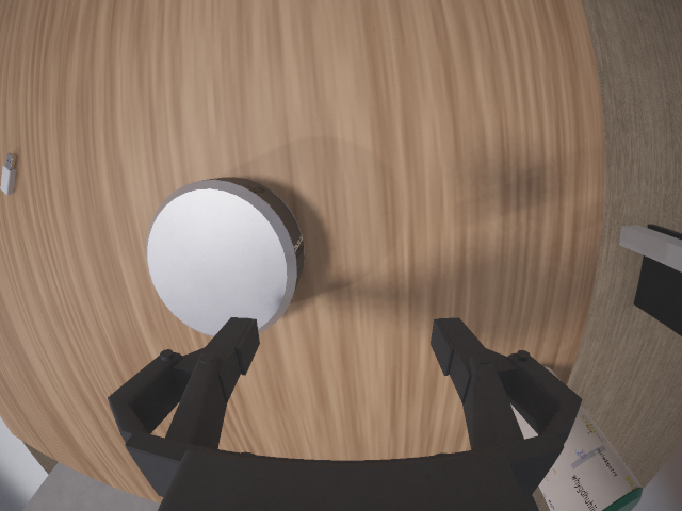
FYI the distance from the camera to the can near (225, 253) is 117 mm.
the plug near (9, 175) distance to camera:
127 mm.
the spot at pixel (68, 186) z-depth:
138 mm.
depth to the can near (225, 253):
117 mm.
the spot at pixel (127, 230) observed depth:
146 mm.
